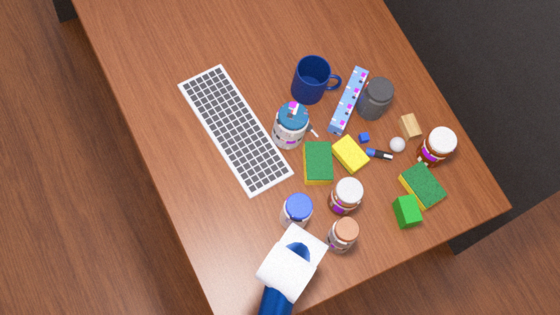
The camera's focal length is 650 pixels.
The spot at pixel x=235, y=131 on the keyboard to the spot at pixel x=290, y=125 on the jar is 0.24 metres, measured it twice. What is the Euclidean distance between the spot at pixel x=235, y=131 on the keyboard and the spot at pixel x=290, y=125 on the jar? 0.24 metres
